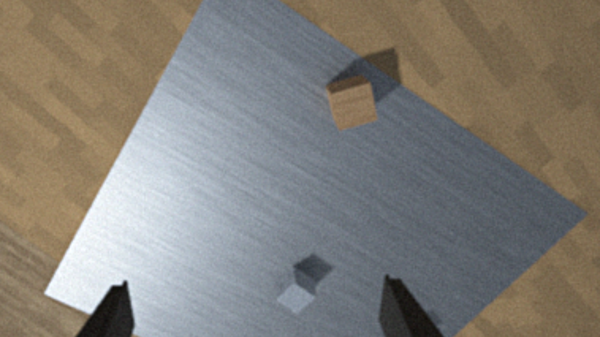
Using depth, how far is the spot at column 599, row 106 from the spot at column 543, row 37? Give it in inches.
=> 3.9
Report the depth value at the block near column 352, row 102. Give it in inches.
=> 15.8
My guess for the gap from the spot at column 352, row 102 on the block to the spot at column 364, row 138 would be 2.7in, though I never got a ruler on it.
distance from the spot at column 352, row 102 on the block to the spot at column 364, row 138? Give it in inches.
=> 2.6
